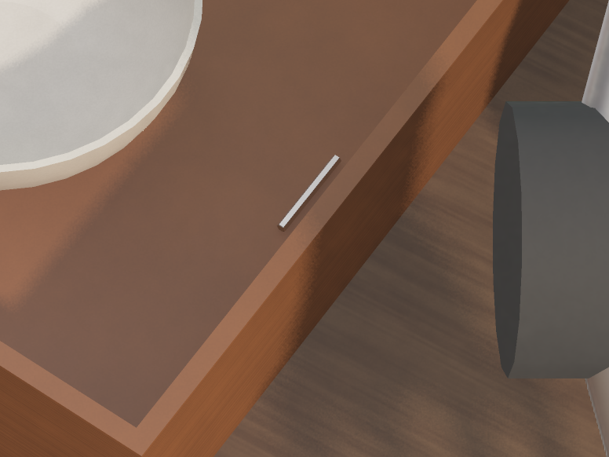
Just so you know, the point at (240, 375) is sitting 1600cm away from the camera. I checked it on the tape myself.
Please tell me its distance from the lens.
I think there's been a mix-up: it looks like 120.3cm, not 1600cm.
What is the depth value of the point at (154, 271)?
approx. 126.4cm
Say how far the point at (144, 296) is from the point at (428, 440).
approx. 11.8cm
